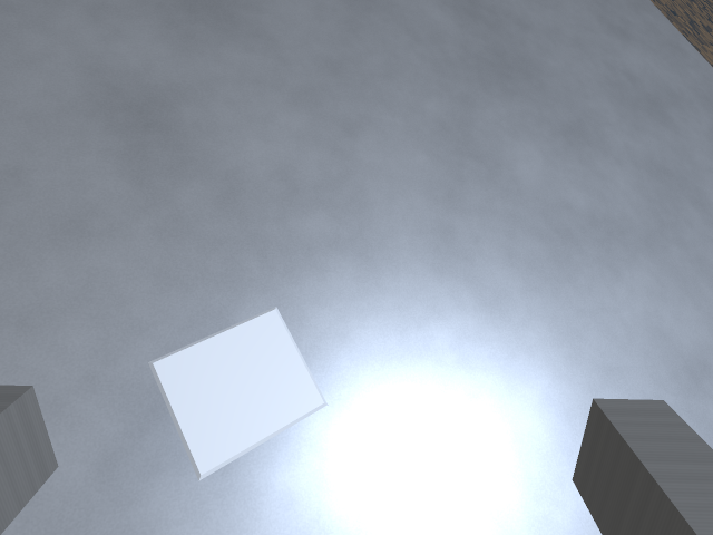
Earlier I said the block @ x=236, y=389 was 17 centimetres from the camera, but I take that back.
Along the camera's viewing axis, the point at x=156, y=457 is 14 centimetres out.
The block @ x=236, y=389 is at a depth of 12 centimetres.
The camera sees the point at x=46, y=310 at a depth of 15 centimetres.
